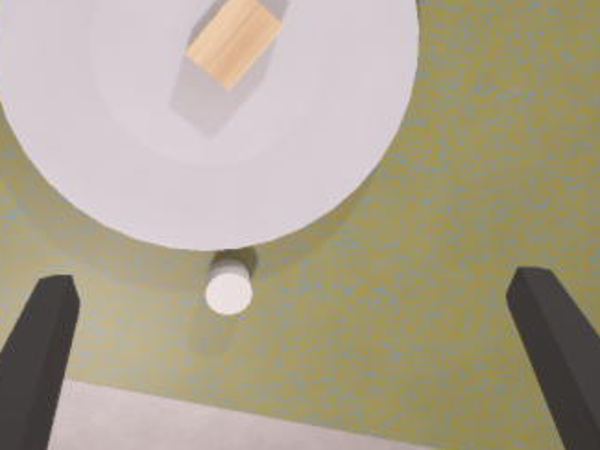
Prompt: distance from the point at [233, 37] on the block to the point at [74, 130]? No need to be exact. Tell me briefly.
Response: 9 cm

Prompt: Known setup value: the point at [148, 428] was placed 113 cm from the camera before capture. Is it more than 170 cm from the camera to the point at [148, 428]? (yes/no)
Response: No

